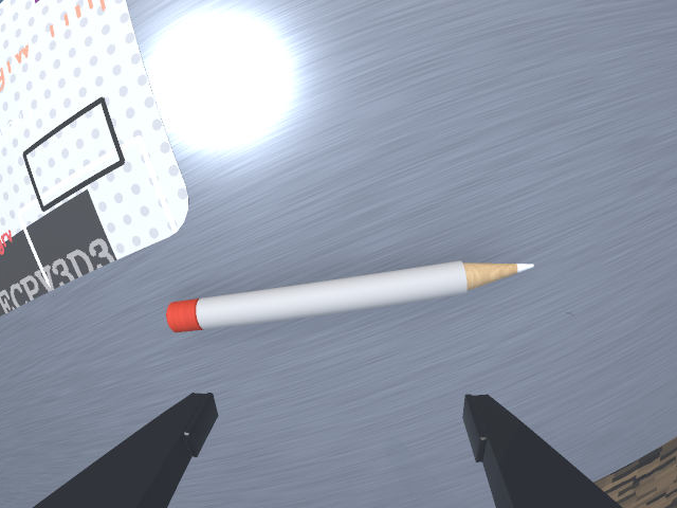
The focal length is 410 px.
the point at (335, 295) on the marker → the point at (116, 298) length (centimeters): 10.1
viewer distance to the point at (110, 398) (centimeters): 18.4
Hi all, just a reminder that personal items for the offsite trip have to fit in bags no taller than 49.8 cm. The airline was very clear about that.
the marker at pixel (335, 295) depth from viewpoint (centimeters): 14.5
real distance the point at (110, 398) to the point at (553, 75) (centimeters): 25.1
